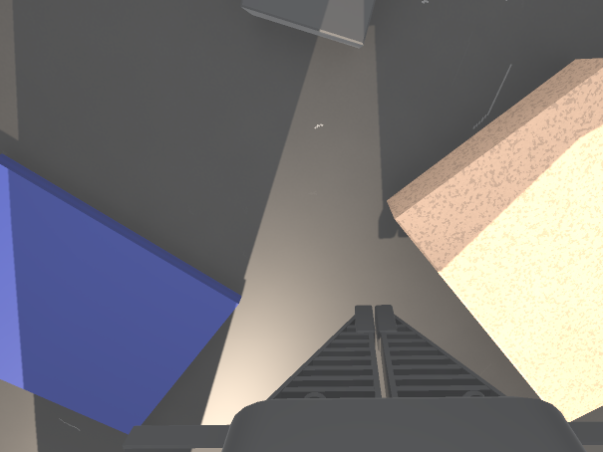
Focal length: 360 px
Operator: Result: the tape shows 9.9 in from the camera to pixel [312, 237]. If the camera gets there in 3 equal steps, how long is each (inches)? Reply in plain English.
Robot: That would be 3.3 in.
